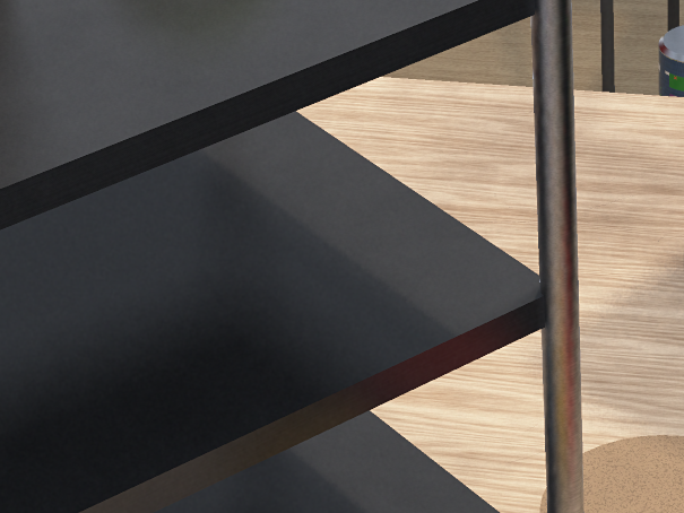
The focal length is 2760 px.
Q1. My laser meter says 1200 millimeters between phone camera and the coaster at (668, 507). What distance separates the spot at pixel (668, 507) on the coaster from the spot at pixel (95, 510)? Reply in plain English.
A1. 314 millimeters

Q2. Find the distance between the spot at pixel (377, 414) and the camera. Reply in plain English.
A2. 1279 millimeters from the camera.

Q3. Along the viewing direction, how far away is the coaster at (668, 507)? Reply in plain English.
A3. The answer is 1200 millimeters.

